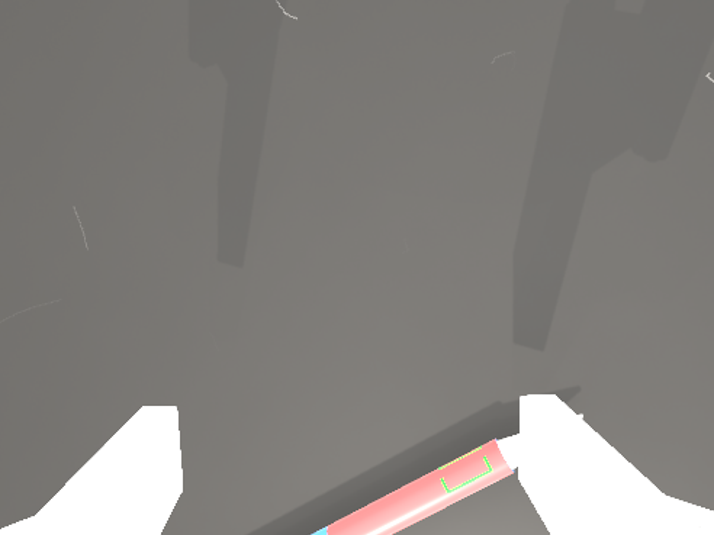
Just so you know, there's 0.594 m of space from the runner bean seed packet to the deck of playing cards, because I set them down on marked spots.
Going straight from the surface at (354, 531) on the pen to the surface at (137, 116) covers 0.125 m.
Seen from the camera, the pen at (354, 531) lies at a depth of 0.146 m.
